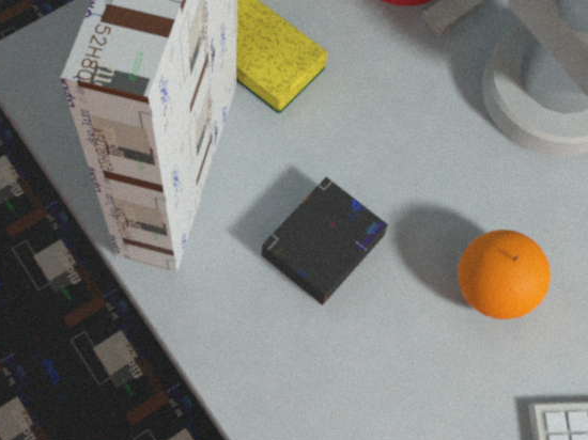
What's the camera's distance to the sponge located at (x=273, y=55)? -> Close to 95.6cm.
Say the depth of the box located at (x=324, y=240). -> Somewhere near 88.3cm.
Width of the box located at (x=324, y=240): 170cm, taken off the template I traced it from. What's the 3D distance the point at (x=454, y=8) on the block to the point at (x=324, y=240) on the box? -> It's about 29.6cm.
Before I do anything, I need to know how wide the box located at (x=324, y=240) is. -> It looks closer to 9.5cm, so I'd double-check that 170cm.
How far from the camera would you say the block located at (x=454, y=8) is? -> Somewhere near 99.9cm.
